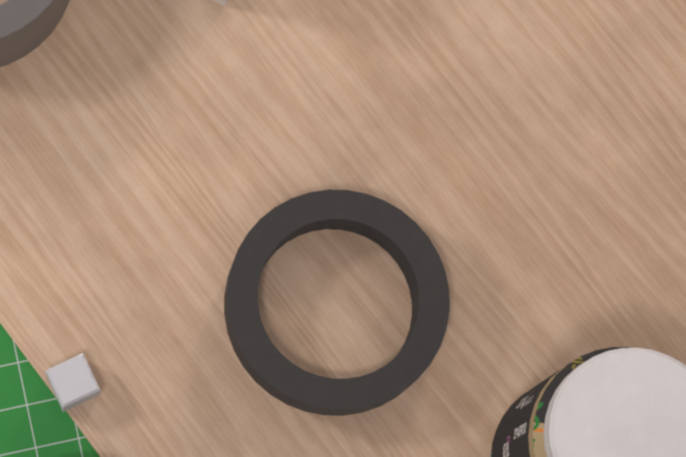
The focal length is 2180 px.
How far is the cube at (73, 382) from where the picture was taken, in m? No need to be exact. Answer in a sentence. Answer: The distance from the camera to the cube at (73, 382) is 1.02 metres.
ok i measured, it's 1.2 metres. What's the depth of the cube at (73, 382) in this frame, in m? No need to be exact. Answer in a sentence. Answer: The camera sees the cube at (73, 382) at a depth of 1.2 metres.
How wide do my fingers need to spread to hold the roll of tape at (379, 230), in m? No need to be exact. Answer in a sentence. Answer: Measured across, the roll of tape at (379, 230) comes to 0.12 metres.
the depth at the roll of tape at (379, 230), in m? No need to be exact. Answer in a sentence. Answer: The roll of tape at (379, 230) has a depth from the camera of 1.22 metres.
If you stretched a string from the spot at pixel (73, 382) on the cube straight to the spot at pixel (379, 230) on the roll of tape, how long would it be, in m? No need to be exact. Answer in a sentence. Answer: The 3D distance between the spot at pixel (73, 382) on the cube and the spot at pixel (379, 230) on the roll of tape comes to 0.19 metres.
